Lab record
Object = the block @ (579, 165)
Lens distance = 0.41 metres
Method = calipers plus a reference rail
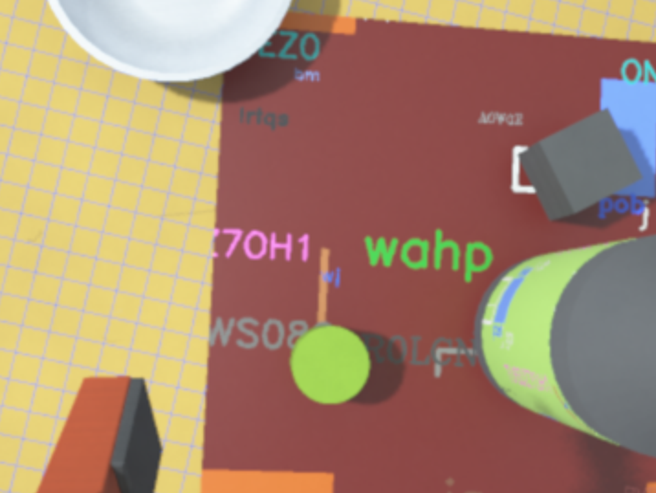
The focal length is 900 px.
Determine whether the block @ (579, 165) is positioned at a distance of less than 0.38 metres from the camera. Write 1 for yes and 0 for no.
0

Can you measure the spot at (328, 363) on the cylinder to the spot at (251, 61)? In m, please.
approximately 0.15 metres

